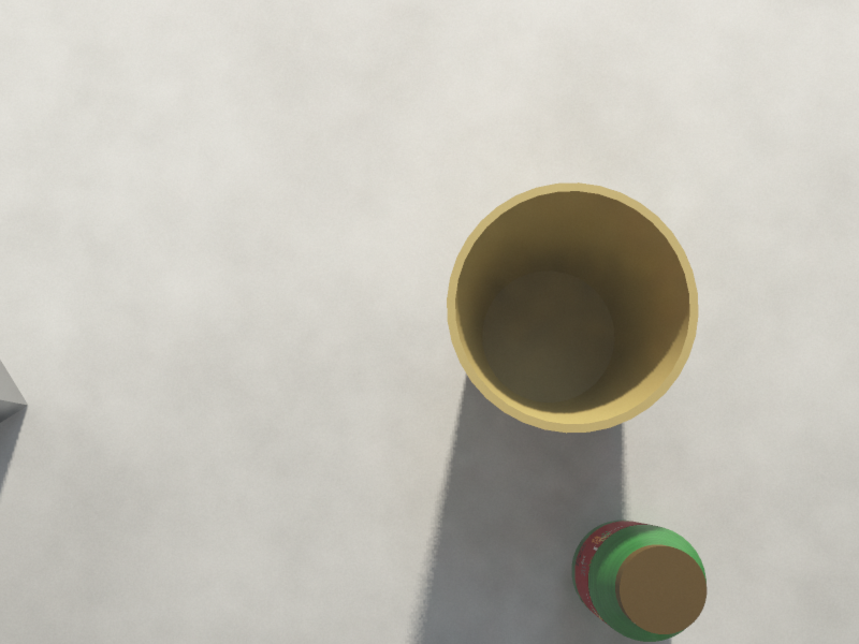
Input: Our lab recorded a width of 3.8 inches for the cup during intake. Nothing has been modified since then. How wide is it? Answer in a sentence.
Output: Width-wise, the cup comes in at 3.8 inches.
